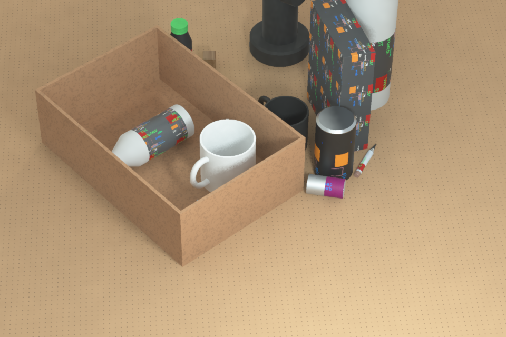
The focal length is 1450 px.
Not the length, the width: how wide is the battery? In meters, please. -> 0.03
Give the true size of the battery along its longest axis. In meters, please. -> 0.06
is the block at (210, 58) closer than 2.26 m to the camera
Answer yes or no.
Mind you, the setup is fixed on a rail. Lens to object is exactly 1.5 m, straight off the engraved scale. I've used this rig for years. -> Yes.
